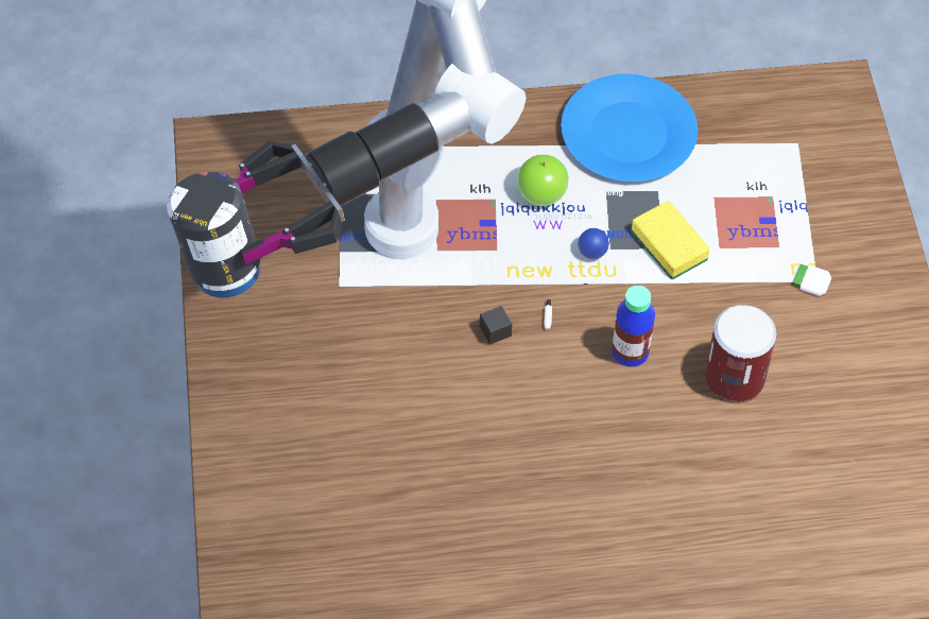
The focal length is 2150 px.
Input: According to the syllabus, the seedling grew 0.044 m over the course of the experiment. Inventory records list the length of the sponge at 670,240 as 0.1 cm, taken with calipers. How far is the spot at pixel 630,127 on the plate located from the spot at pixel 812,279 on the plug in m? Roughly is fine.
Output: approximately 0.3 m
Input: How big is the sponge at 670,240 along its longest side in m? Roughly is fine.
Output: I think there's been a mix-up: it looks like 0.1 m, not 0.1 cm.
